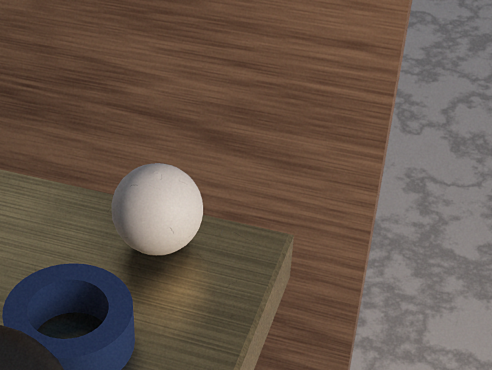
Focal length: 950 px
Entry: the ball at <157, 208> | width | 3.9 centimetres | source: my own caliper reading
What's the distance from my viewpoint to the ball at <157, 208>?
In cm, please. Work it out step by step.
Actual size: about 3.9 cm (from the question)
Edge pixels: (111, 209), (202, 209)
Size in the image = 202 - 111 = 91 px
Depth = focal length * actual size / size in the image = 950 * 3.9 / 91 = 40.7 cm
